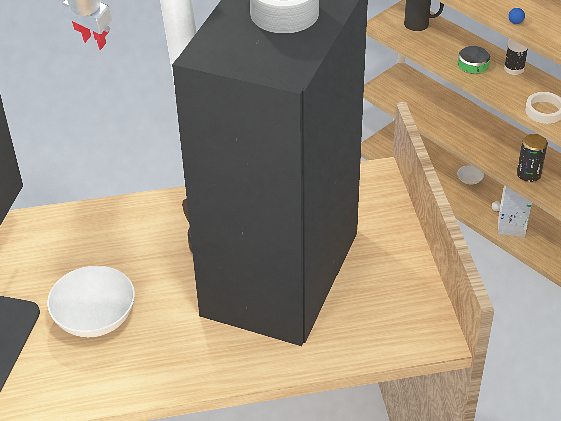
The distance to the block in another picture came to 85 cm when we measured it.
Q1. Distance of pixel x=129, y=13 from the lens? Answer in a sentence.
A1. The z-distance from the camera to pixel x=129, y=13 is 395 cm.

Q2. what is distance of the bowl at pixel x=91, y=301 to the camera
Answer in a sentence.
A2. The distance between the lens and the bowl at pixel x=91, y=301 is 198 cm.

